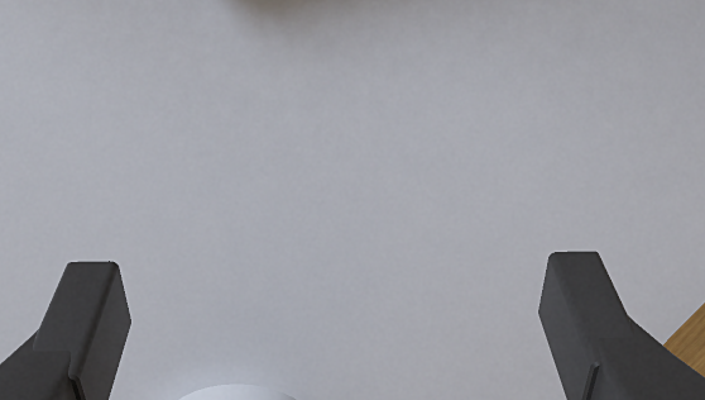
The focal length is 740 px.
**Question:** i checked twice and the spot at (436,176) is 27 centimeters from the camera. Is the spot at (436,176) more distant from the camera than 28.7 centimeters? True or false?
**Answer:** false

